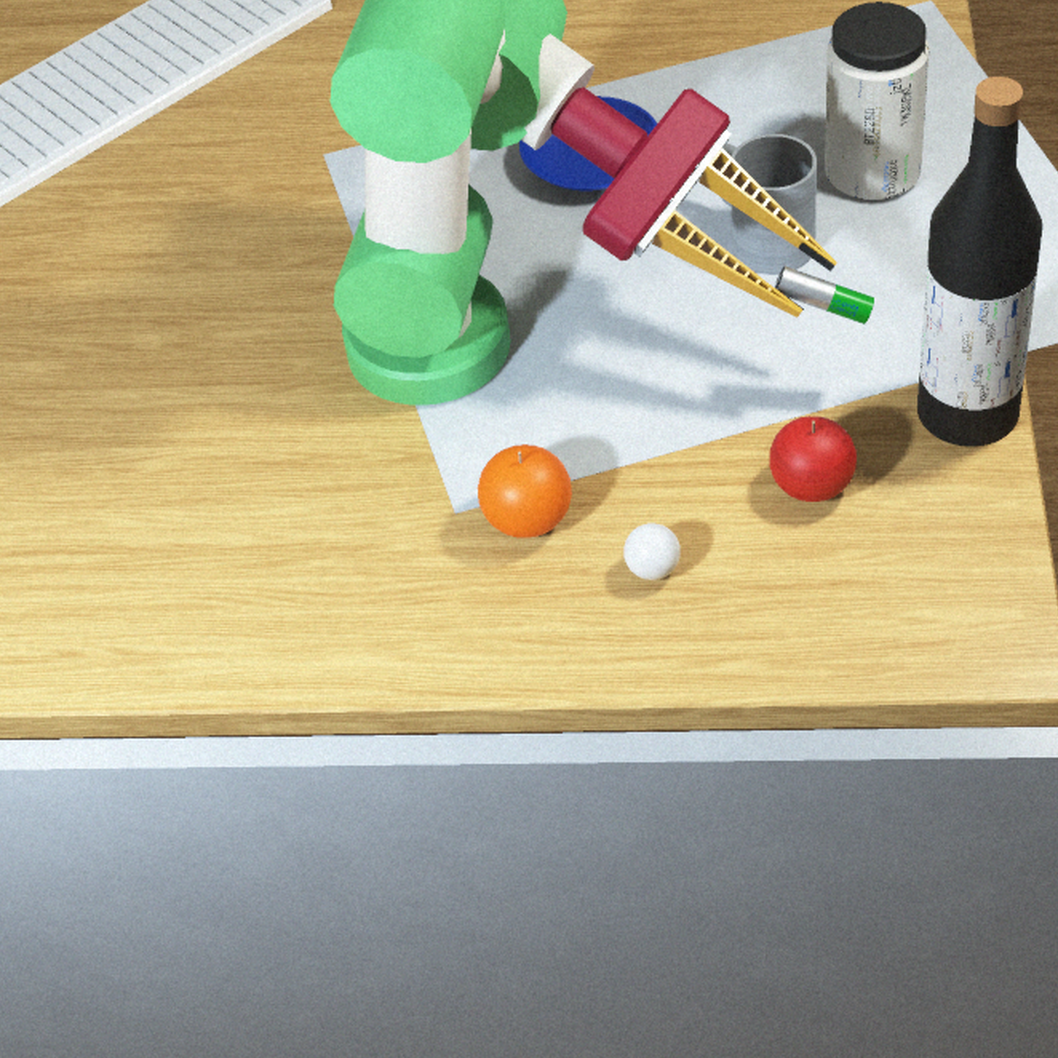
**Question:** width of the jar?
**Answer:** Roughly 0.08 m.

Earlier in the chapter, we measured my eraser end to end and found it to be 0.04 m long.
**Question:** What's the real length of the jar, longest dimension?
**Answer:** That's around 0.16 m.

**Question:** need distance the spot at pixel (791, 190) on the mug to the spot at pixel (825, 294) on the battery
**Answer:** roughly 0.14 m

